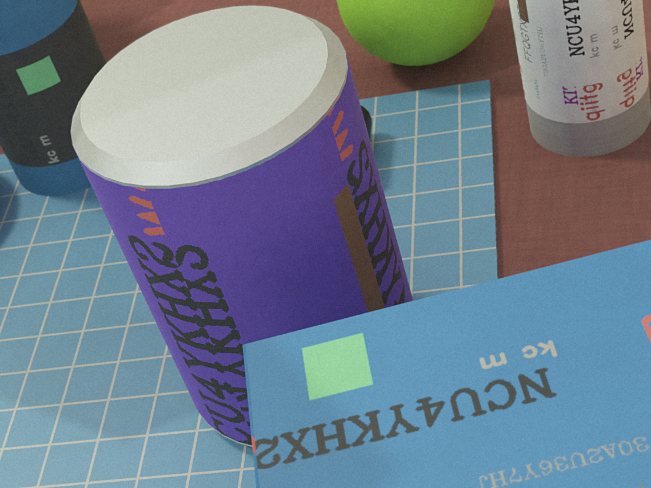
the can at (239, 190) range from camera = 0.3 m
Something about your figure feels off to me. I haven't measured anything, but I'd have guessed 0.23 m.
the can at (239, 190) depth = 0.3 m
